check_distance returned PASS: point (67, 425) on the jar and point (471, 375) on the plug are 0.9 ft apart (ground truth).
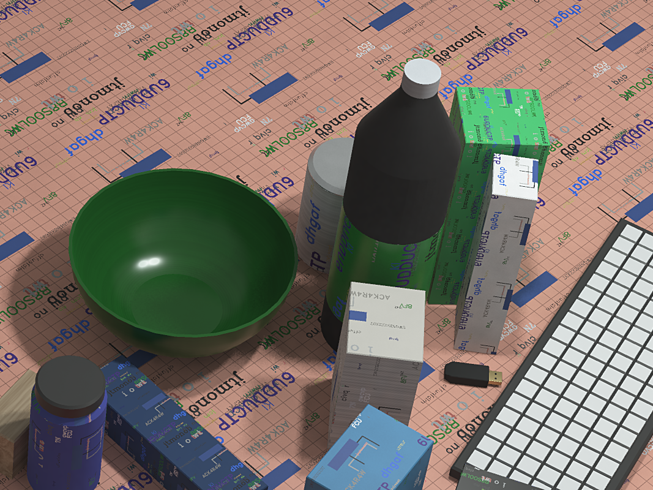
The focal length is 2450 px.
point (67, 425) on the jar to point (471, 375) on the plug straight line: 0.9 ft
